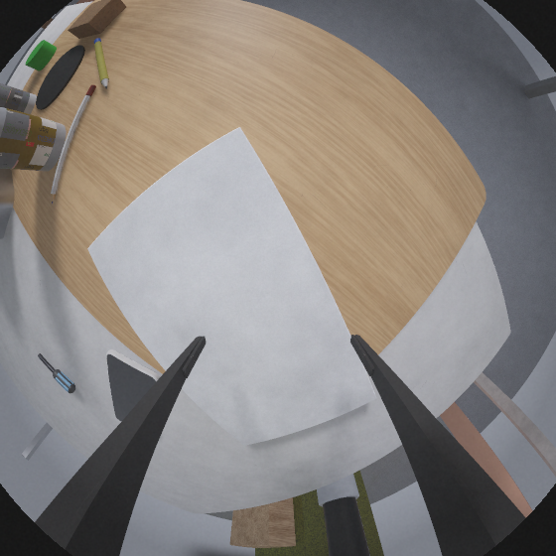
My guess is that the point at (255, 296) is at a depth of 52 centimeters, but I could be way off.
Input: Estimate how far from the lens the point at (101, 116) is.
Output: 11 centimeters.
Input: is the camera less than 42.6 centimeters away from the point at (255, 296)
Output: Yes.
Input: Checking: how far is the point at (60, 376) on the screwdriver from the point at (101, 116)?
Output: 34.5 centimeters.
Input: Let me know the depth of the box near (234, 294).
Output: 13.4 centimeters.
